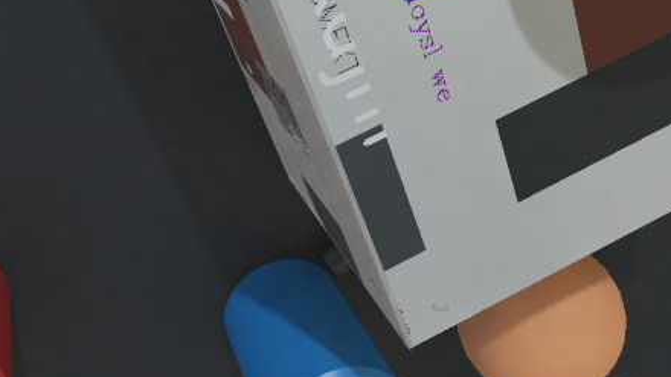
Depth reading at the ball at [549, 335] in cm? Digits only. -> 20.8
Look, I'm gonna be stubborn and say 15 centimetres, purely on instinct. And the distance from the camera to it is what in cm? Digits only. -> 20.8
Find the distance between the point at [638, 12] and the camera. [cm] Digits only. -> 13.4
